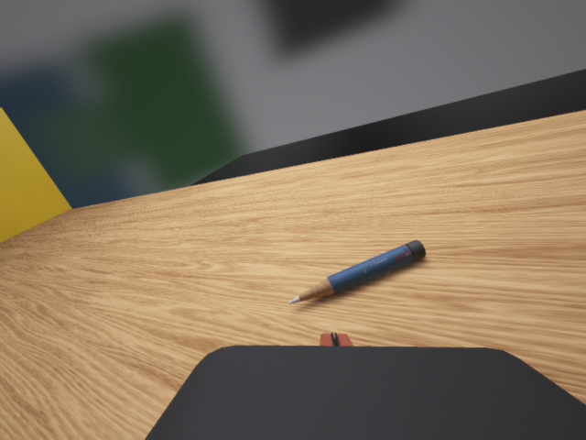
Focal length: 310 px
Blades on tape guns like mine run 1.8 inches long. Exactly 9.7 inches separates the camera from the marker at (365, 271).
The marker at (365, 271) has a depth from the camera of 9.7 inches.
